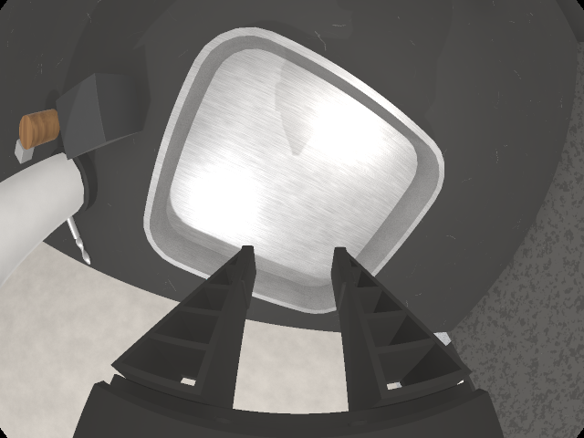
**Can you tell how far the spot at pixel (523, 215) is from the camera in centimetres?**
25.3 cm.

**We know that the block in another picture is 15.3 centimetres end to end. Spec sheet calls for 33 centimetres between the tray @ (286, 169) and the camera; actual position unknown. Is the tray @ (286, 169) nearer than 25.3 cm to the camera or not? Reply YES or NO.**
YES.

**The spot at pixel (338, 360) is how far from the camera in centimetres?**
55.5 cm.

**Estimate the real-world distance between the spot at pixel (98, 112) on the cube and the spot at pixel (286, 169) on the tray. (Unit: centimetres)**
17.2 cm.

